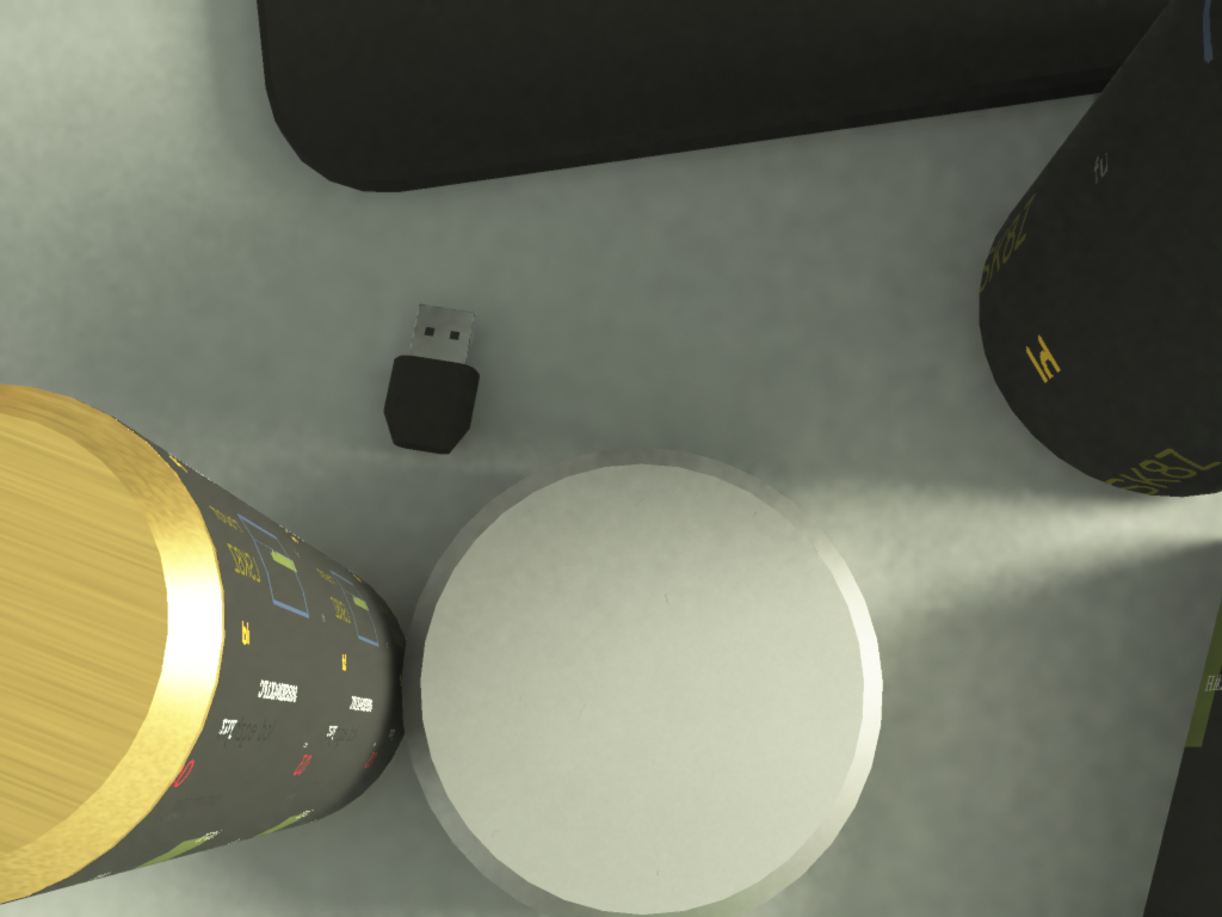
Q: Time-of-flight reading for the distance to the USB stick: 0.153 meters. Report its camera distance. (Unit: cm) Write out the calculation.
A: Distance from the camera = 15.3 cm, as given
No estimate is needed, so the answer is 15.3 cm.
